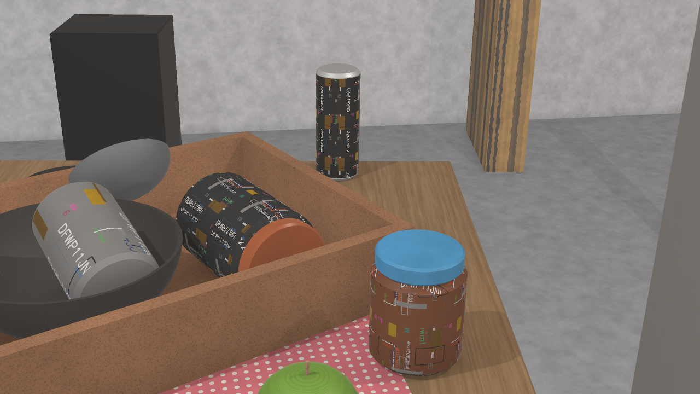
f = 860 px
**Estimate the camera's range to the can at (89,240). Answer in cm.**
68.4cm

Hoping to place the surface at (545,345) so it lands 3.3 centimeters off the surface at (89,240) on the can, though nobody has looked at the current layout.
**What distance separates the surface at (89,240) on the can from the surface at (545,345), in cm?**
187.6cm

